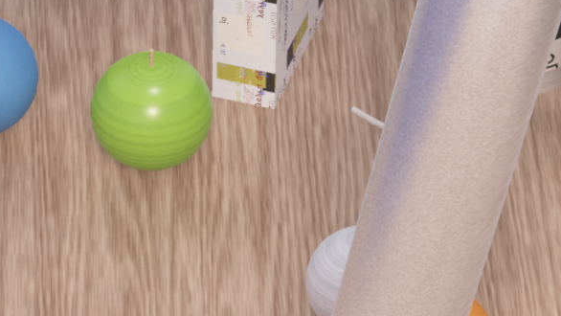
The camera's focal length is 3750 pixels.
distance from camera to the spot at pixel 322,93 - 207 cm
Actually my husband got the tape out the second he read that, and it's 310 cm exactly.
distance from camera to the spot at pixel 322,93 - 310 cm
